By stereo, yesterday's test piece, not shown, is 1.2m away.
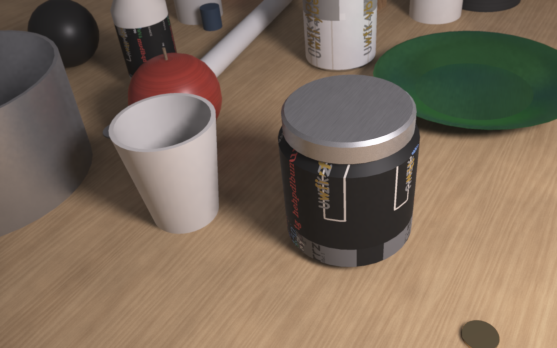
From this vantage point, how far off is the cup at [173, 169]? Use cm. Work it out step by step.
Physical span: about 6.1 cm
Opposite edges: (134, 183), (216, 139)
Span in the image = sqrt((216 - 134)^2 + (183 - 139)^2) = 93 px
Focal length: about 530 px
Distance from the camera = focal length * physical span / span in the image = 530 * 6.1 / 93 = 34.8 cm
